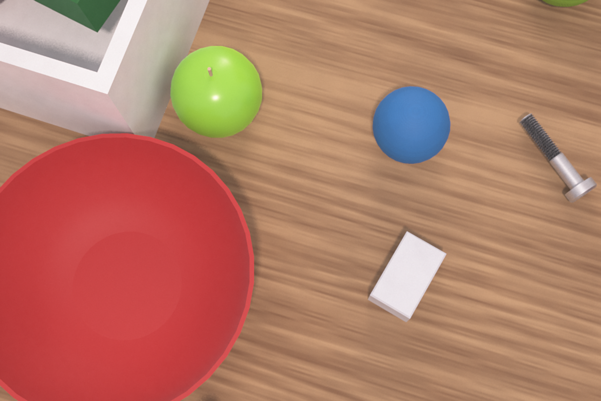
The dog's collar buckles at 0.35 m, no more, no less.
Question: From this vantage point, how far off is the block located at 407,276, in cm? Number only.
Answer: 54.6

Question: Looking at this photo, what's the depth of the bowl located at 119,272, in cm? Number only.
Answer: 57.2

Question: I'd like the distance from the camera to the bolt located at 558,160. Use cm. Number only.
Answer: 57.5

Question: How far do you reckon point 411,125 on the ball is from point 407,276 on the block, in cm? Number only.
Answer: 10.6

